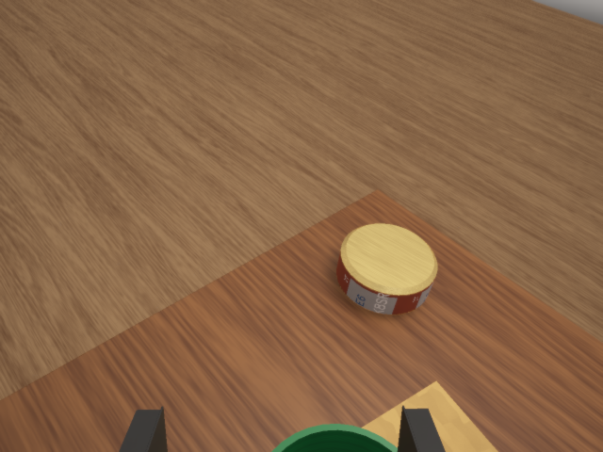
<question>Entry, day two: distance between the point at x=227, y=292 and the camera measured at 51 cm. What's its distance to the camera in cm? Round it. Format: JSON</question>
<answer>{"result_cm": 51}</answer>
